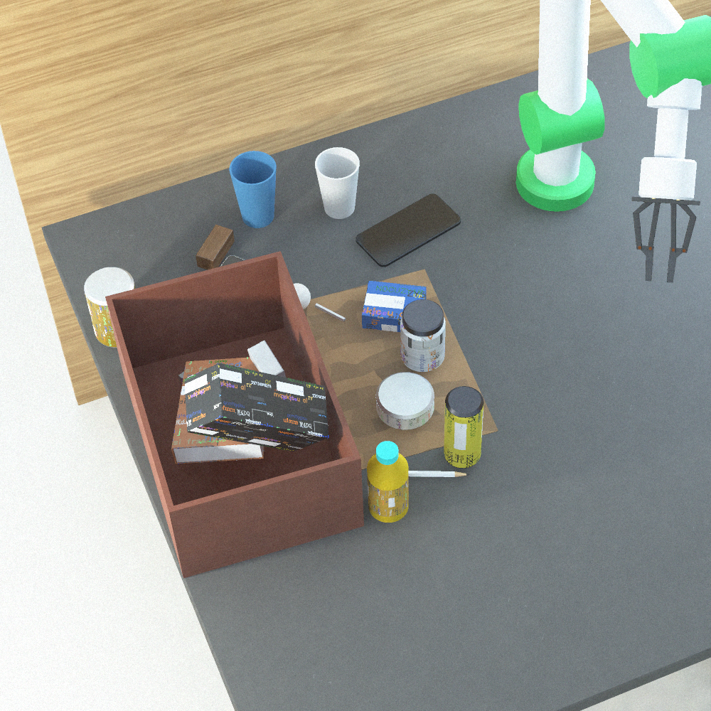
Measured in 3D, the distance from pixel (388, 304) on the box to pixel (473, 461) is 0.3 m.
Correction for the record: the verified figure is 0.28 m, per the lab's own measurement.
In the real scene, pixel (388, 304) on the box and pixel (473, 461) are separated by 0.28 m, point to point.
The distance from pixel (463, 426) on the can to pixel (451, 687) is 0.33 m.
